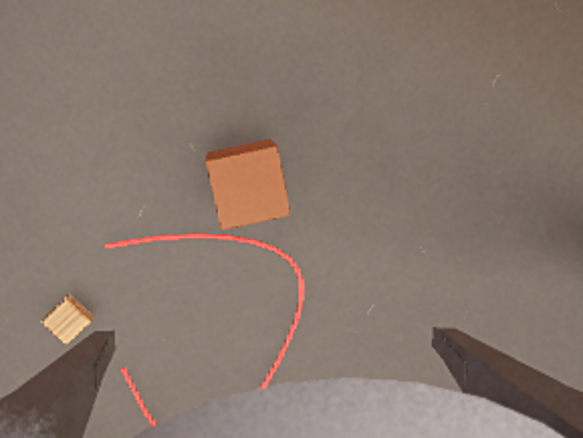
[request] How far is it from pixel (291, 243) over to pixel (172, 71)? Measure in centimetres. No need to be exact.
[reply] 17cm
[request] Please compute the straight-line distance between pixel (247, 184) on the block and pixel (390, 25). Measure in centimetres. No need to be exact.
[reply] 16cm
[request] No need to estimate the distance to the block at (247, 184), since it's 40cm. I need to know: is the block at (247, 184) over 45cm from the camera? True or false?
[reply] False
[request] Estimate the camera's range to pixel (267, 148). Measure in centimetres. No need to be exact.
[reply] 40cm
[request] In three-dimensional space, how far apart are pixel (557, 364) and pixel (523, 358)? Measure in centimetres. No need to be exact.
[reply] 3cm
